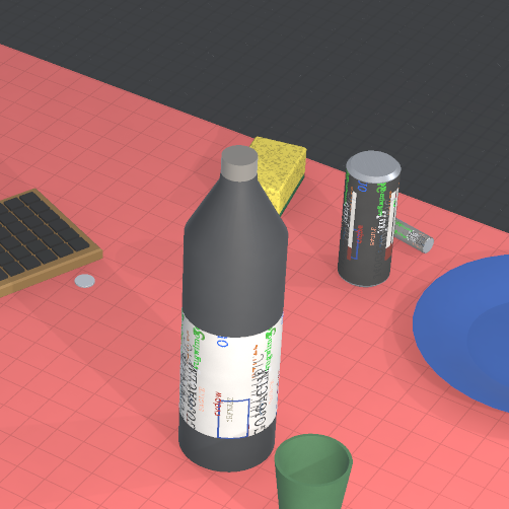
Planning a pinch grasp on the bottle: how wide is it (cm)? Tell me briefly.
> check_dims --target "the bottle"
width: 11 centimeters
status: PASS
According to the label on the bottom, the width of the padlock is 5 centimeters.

Width-wise, the bottle comes in at 11 centimeters.

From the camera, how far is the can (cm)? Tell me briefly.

The can is at a depth of 254 centimeters.

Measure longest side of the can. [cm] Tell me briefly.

The overall length of the can works out to 18 centimeters.

